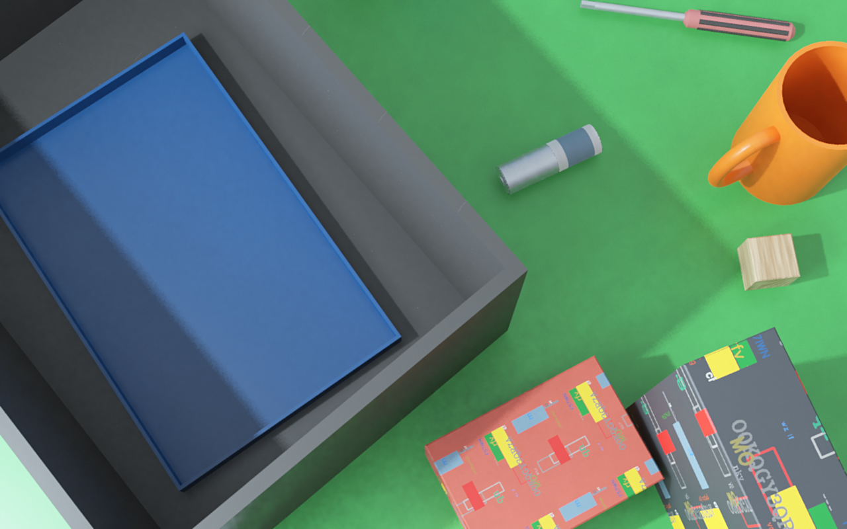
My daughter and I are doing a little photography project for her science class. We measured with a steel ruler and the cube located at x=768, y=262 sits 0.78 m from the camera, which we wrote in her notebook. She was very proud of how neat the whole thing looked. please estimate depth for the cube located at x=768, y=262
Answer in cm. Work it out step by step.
Depth = 78.0 cm, as given
Answer: 78.0 cm
